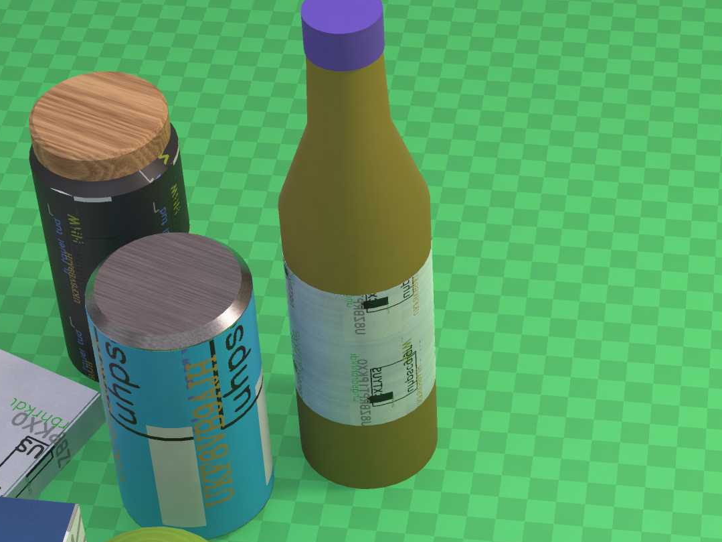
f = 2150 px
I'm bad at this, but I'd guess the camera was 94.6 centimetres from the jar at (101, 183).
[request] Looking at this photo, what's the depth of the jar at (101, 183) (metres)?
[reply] Approximately 0.884 m.
